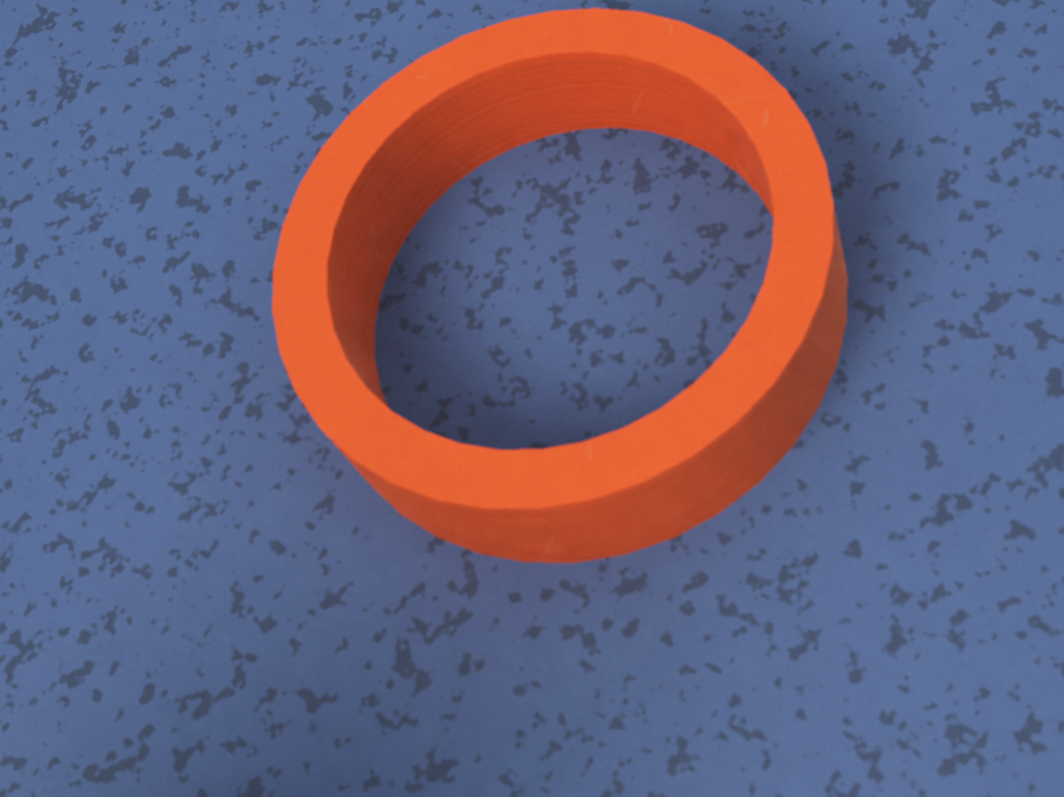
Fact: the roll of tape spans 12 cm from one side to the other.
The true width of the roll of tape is 12 cm.
